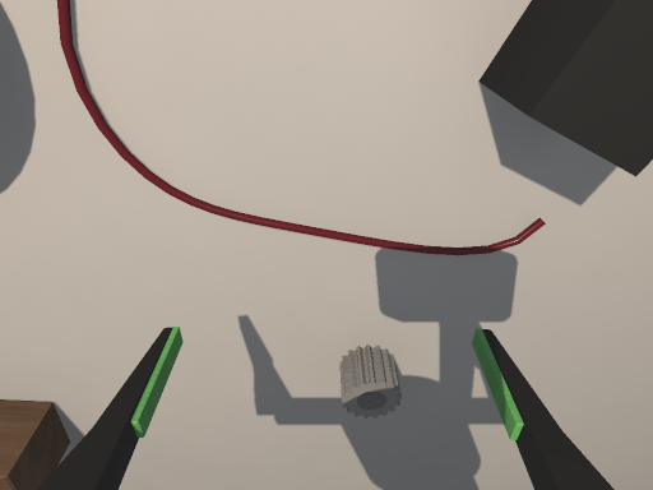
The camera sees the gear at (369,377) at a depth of 0.184 metres.
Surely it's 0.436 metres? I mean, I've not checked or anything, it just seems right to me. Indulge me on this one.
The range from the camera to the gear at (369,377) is 0.184 metres.
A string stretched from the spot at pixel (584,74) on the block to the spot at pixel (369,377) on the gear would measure 0.139 metres.
